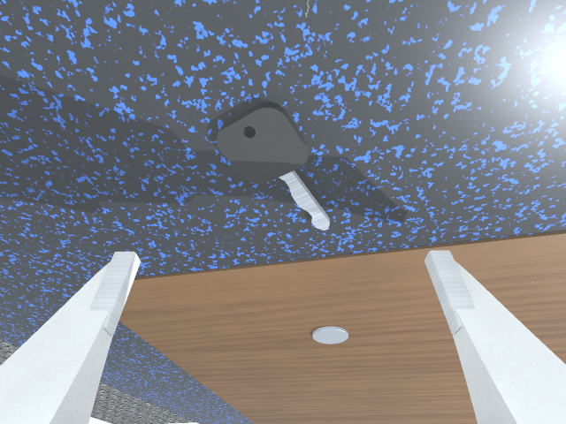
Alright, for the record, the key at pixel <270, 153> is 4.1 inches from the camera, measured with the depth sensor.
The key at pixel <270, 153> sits 4.1 inches from the camera.
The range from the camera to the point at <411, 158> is 4.2 inches.
